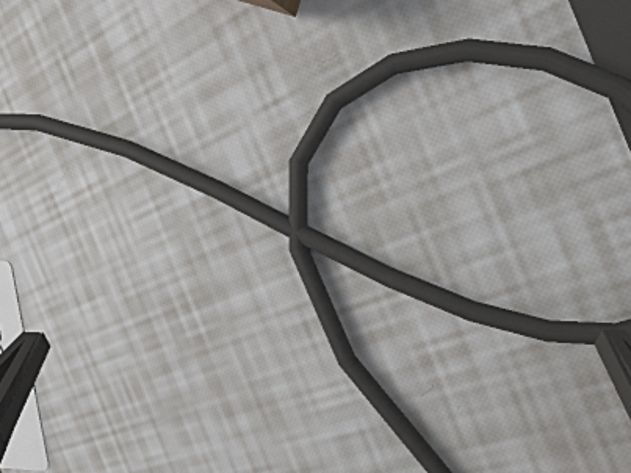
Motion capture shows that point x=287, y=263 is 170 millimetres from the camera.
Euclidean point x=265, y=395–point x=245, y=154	78 millimetres.
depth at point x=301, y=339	172 millimetres.
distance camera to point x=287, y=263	170 millimetres.
